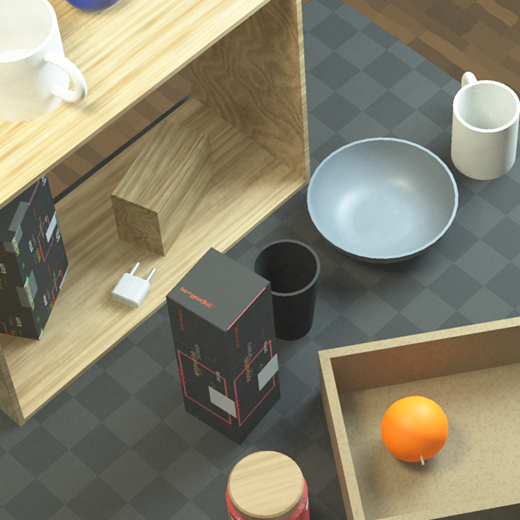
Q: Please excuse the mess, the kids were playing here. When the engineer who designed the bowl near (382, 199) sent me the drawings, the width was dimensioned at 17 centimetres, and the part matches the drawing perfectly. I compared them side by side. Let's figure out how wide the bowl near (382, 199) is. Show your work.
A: Real size ≈ 17.0 cm (your figure)
Answer: 17.0 cm
